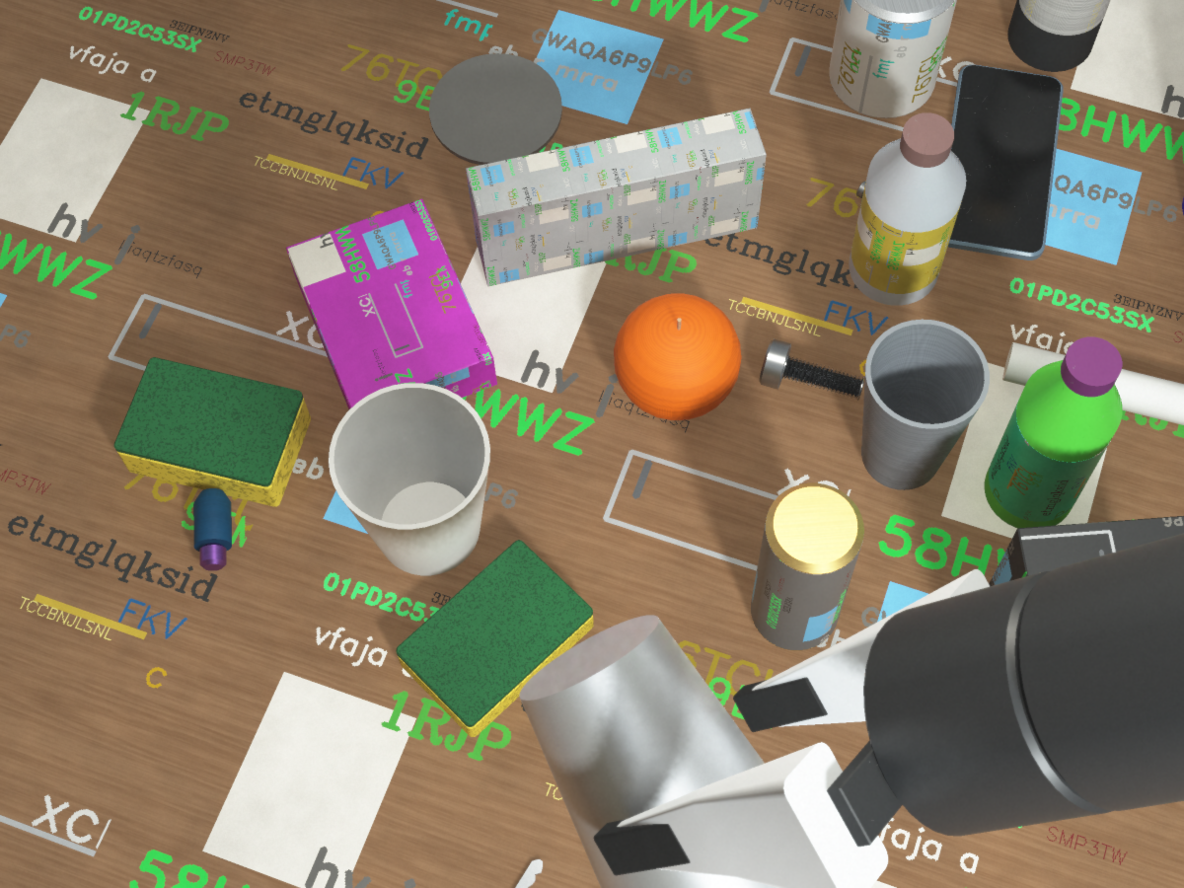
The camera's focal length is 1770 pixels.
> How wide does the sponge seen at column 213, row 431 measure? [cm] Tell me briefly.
7.2 cm wide.
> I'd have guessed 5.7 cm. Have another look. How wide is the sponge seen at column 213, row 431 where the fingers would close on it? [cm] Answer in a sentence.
That'd be about 7.2 cm.
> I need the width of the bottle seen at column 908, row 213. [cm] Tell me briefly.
Around 5.8 cm across.
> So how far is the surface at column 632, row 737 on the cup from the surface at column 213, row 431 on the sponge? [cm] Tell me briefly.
52.9 cm or so.
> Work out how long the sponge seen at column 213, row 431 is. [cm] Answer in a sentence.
I'd say 10.7 cm.
